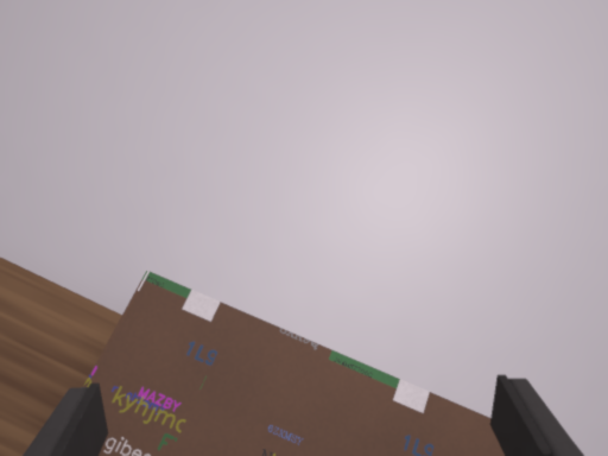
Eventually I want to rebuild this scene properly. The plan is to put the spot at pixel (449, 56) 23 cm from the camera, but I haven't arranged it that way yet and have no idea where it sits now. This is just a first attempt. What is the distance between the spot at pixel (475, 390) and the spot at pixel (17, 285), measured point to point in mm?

134

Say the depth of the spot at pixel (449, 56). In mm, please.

198

